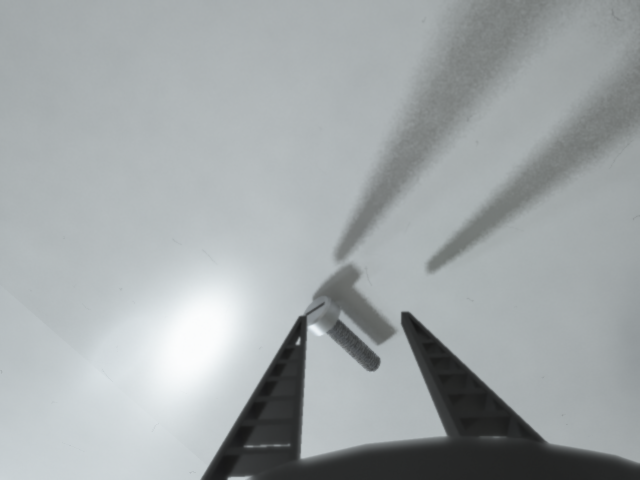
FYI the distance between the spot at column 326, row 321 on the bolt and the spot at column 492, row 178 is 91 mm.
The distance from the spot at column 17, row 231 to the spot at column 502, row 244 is 229 mm.
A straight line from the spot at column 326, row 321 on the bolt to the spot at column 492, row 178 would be 91 mm long.
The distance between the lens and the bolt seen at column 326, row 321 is 144 mm.
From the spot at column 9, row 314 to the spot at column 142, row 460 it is 154 mm.
